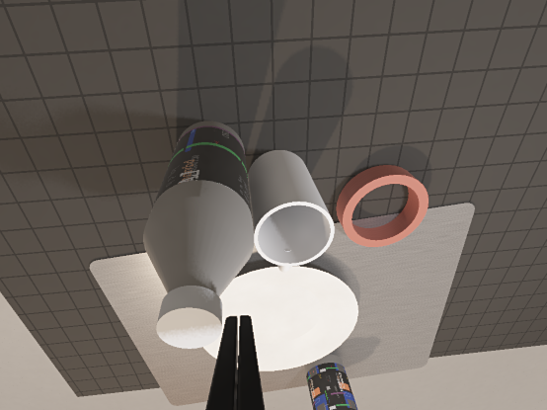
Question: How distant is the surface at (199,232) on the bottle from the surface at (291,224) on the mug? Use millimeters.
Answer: 161 mm

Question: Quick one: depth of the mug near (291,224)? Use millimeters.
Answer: 314 mm

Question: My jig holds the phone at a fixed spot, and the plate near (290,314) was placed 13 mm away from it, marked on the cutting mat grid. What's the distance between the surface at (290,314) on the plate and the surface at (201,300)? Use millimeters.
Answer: 343 mm

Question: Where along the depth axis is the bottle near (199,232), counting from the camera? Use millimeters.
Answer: 164 mm

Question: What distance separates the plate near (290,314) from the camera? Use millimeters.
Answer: Roughly 454 mm. The 13 mm figure must have the wrong number or unit.

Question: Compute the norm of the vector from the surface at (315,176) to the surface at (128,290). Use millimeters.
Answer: 283 mm

